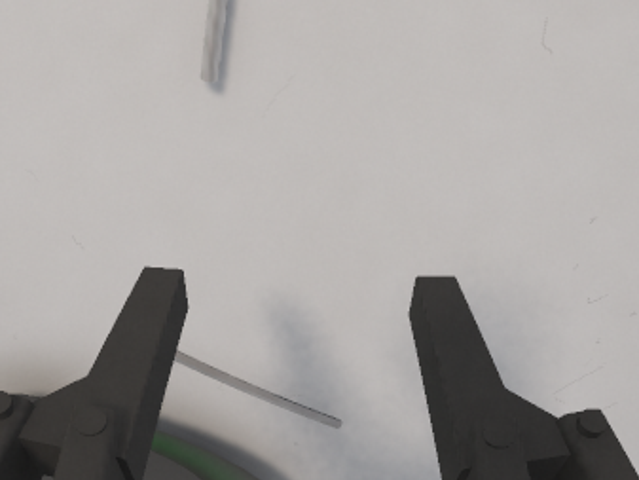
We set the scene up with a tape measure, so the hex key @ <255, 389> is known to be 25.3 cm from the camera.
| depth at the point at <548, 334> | 23.8 cm |
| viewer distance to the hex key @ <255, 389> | 25.3 cm |
